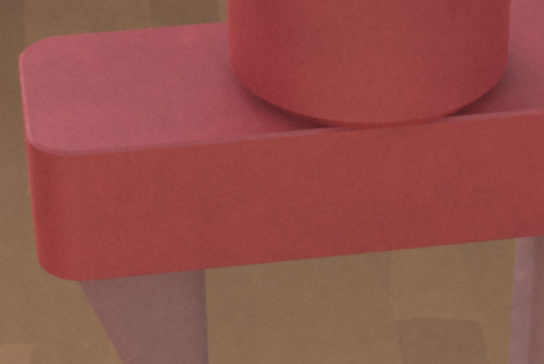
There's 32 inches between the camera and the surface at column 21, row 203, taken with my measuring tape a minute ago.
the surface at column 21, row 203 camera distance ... 32 inches
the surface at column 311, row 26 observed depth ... 13 inches
